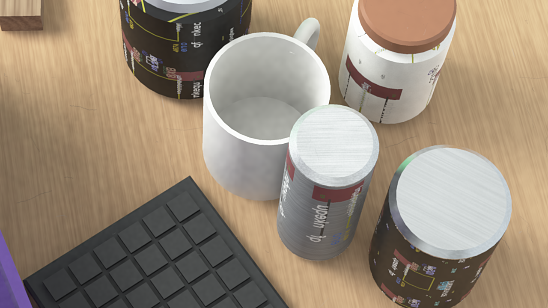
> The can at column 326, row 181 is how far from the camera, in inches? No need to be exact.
32
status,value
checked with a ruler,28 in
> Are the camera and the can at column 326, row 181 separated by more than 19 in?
Yes
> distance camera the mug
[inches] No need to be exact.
34
